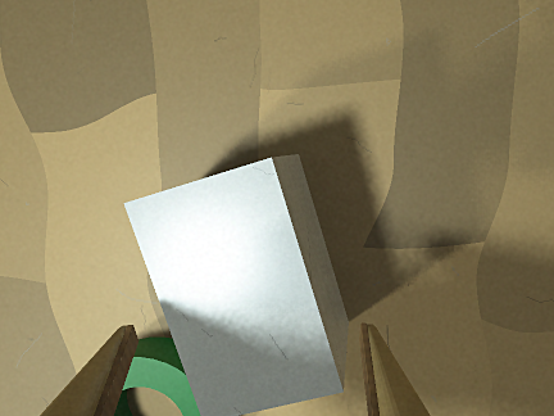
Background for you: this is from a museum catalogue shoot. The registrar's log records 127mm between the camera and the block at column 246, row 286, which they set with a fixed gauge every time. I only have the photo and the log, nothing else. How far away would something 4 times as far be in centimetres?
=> 50.8 cm
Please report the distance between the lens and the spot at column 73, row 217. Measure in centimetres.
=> 19.1 cm
